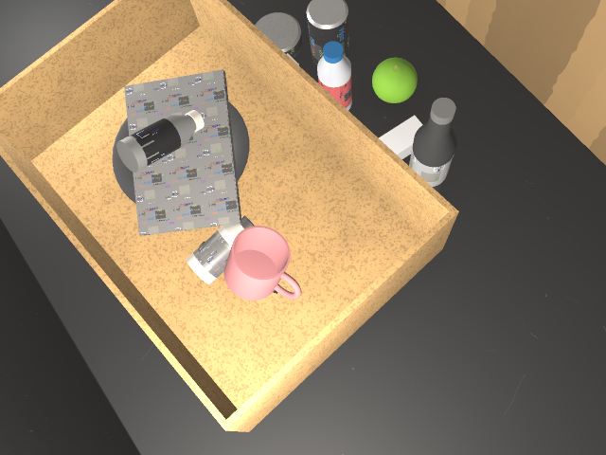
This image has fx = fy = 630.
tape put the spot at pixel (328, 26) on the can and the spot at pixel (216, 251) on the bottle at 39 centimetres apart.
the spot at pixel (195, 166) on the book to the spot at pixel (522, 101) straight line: 54.6 centimetres
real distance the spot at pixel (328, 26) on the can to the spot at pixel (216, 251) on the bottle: 39 centimetres
